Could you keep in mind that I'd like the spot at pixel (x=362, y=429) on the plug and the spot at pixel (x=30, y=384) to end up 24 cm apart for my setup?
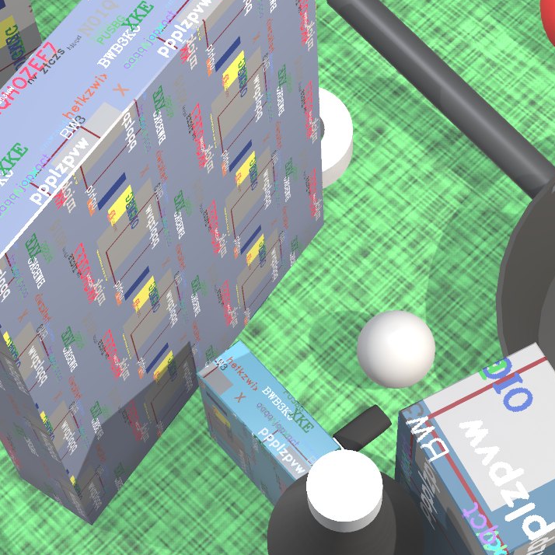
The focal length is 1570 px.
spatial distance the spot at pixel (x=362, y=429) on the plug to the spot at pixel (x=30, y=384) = 23.1 cm.
